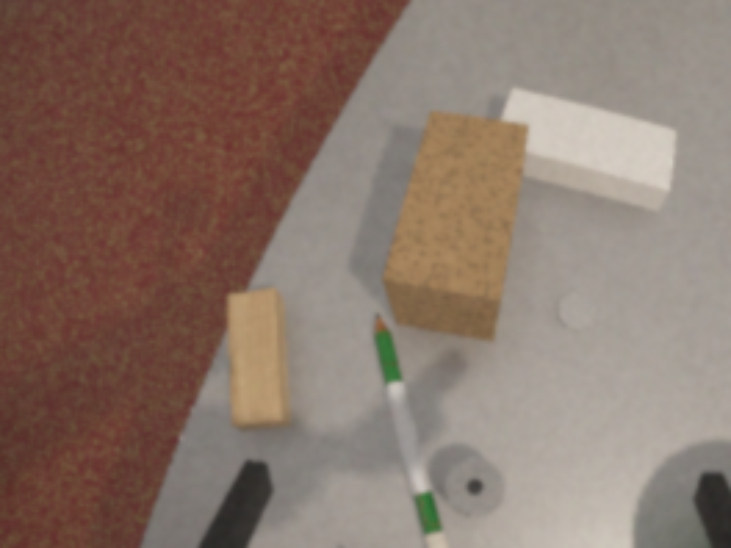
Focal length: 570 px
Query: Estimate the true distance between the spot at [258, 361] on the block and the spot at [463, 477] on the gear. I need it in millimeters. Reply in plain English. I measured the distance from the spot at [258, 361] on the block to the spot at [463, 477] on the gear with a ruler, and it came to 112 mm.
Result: According to the information above, 112 mm.
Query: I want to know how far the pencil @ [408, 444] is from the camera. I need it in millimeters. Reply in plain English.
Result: That's 256 mm.
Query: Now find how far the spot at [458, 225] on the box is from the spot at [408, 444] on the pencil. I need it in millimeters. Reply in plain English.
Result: 103 mm
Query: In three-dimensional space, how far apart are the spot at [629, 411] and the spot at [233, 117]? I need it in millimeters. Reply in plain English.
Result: 1412 mm
